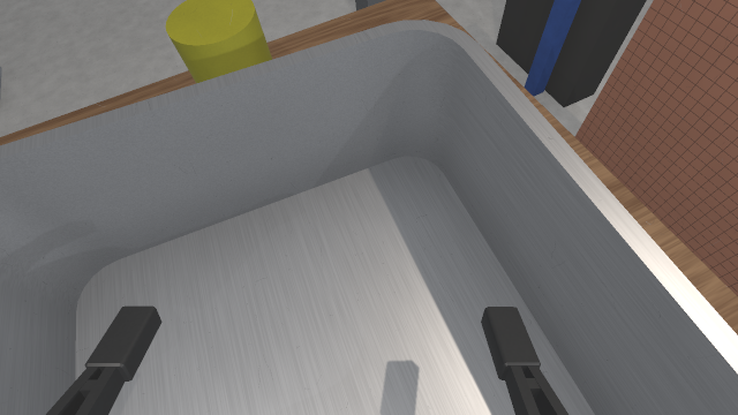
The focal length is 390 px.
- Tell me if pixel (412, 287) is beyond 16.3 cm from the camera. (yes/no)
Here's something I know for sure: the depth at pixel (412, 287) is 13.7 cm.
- no
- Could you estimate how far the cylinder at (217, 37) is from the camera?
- 13.4 cm from the camera.
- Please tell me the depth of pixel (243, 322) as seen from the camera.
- Depth: 13.5 cm.
